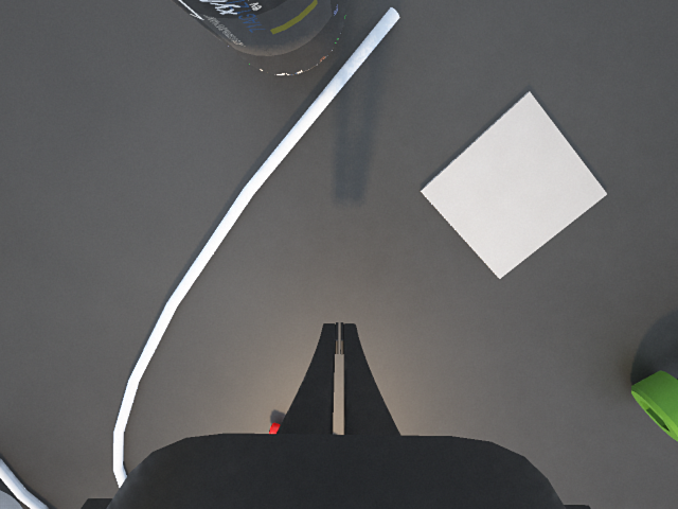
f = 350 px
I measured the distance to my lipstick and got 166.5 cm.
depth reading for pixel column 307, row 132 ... 16.1 cm
